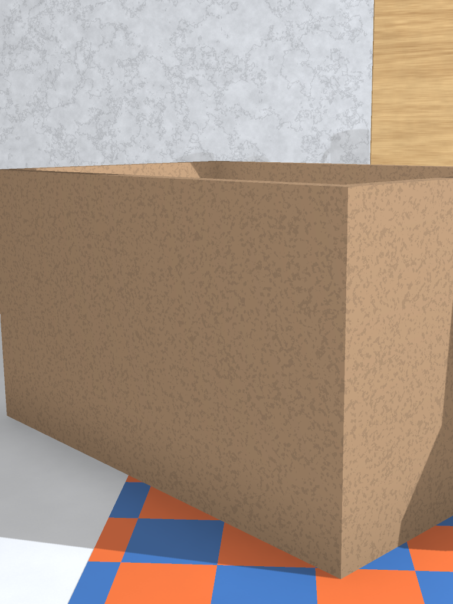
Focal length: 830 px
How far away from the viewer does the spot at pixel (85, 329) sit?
485 millimeters, roughly.
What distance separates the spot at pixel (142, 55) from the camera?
Depth: 3780 millimeters.
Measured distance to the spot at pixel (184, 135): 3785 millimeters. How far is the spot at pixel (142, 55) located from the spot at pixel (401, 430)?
It comes to 3634 millimeters.
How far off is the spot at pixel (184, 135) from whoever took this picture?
I'll go with the given 3785 millimeters.
